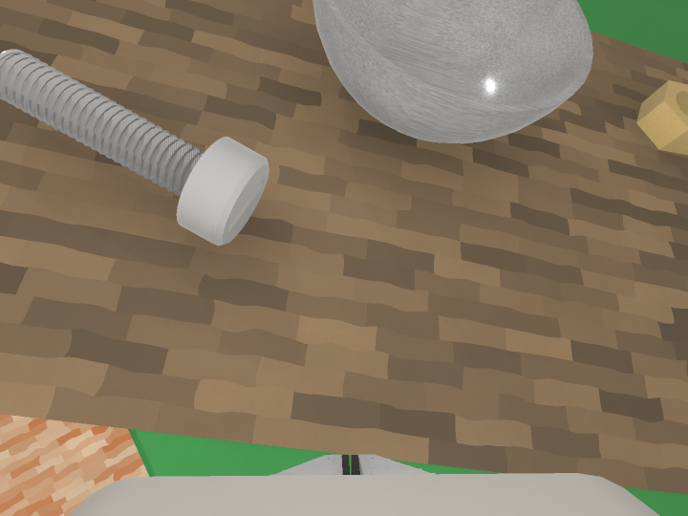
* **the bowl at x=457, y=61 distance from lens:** 25 cm
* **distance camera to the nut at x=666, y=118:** 27 cm
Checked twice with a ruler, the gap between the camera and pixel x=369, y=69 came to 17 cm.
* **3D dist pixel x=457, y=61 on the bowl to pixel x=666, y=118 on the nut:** 13 cm
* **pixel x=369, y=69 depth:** 17 cm
